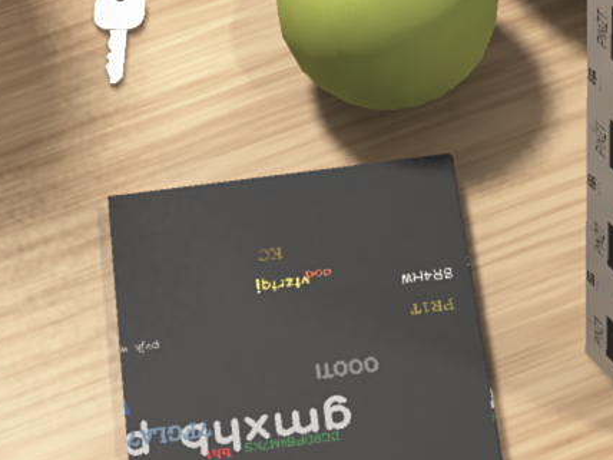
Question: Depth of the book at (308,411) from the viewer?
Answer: 103.8 cm

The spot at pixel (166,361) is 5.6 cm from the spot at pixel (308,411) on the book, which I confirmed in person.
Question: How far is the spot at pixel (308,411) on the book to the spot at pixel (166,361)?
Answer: 5.6 cm

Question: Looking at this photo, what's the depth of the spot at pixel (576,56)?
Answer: 117.7 cm

